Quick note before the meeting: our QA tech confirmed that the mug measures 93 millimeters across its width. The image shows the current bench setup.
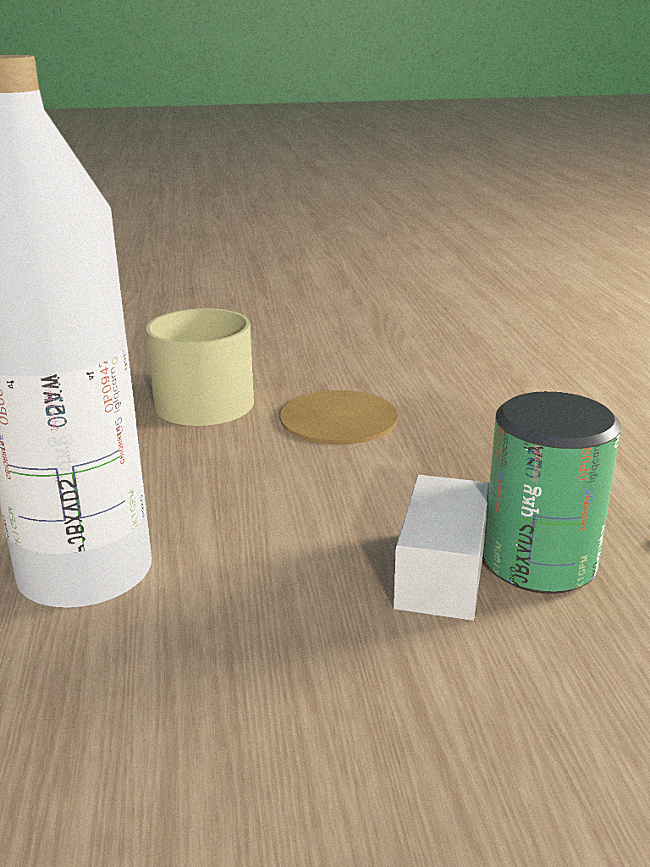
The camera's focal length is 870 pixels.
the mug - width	93 millimeters
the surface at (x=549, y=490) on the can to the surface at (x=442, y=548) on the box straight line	75 millimeters
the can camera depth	536 millimeters
